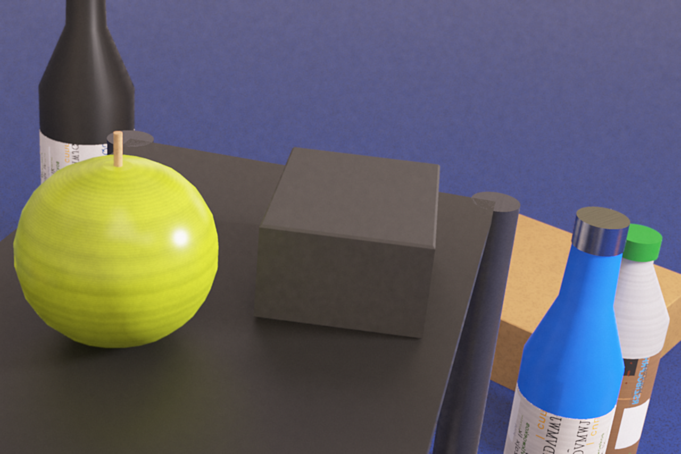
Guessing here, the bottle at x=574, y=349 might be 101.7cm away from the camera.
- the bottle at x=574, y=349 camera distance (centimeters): 61.3
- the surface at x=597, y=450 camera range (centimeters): 64.2
